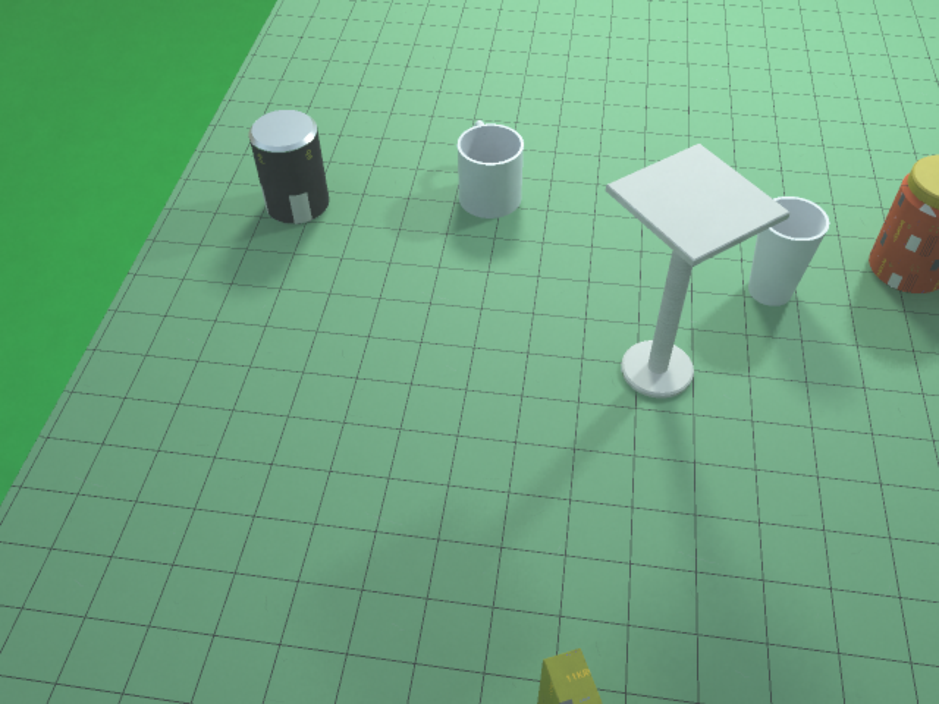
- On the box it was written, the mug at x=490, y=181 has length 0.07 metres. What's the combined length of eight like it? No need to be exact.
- 0.56 metres
